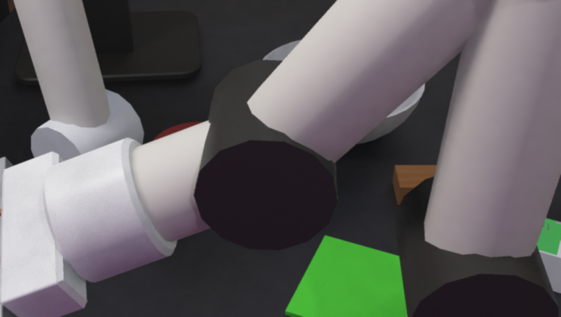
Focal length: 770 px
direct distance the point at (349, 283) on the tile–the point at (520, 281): 28.6 centimeters
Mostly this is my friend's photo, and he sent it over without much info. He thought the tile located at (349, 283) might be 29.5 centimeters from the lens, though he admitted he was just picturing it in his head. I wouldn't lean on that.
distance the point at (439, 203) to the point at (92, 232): 18 centimeters
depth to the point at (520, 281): 36.4 centimeters
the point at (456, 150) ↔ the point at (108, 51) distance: 66.1 centimeters
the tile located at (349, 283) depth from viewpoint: 64.1 centimeters
